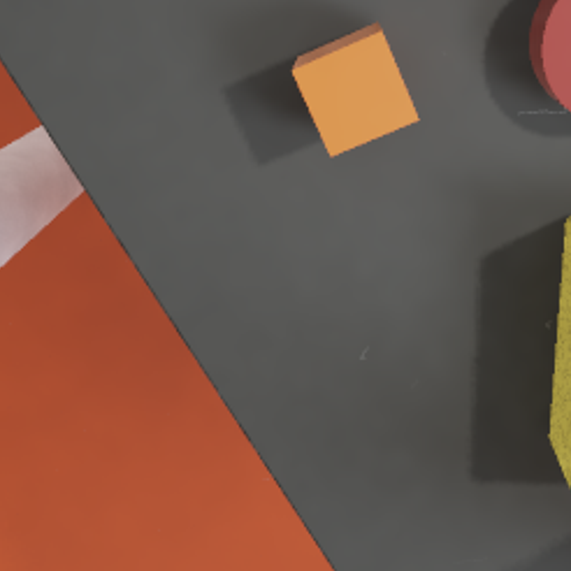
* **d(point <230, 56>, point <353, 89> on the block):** 0.053m
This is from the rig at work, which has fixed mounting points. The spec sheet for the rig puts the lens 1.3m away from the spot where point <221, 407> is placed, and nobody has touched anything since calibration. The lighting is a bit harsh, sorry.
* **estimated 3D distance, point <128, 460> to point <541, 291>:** 1.163m
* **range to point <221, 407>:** 1.3m
